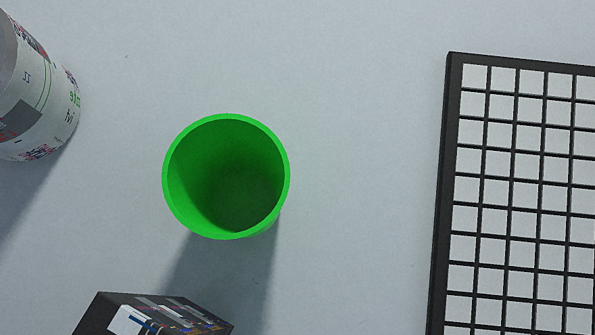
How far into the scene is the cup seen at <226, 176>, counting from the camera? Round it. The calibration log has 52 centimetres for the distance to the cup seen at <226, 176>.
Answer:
52 centimetres
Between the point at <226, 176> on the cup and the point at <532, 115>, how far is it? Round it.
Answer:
approx. 22 centimetres
